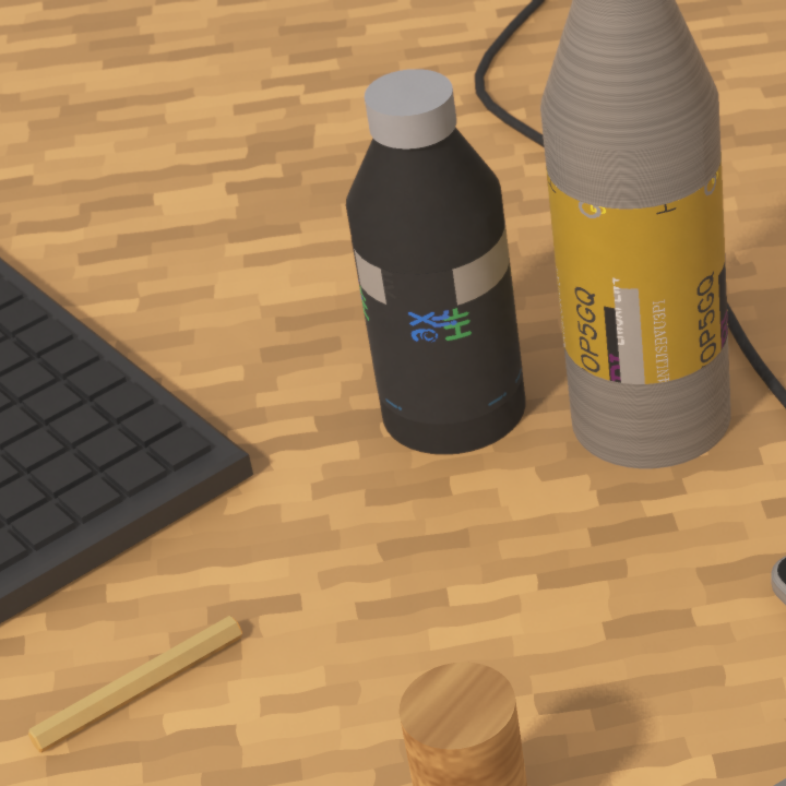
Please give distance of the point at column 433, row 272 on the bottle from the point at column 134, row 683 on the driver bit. about 6.7 in
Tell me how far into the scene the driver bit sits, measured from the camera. about 27.9 in
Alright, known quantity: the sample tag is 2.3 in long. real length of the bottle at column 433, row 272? about 5.7 in
